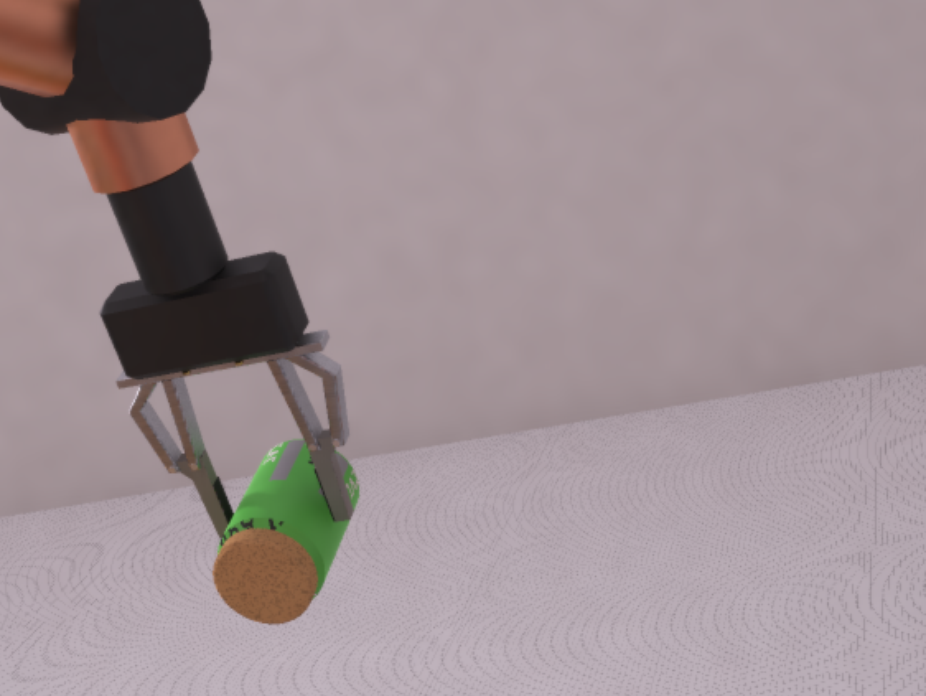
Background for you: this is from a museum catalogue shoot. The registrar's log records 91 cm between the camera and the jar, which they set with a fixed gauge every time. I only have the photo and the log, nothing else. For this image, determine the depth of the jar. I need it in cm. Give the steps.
Distance from the camera: about 91.0 cm (from the question)
There's nothing to calculate: the depth is 91.0 cm.
